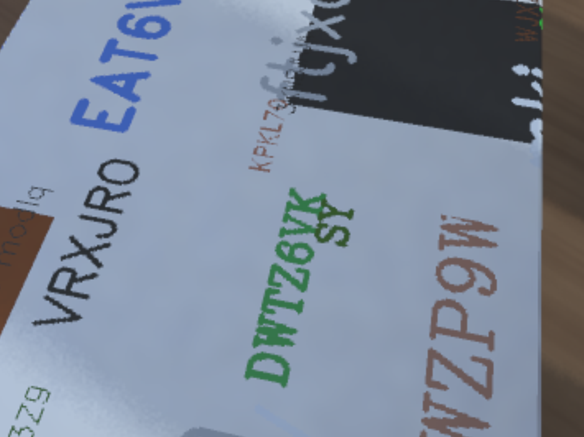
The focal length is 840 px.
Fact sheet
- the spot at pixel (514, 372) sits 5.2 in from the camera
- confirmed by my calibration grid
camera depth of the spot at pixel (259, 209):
5.8 in
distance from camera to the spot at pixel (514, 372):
5.2 in
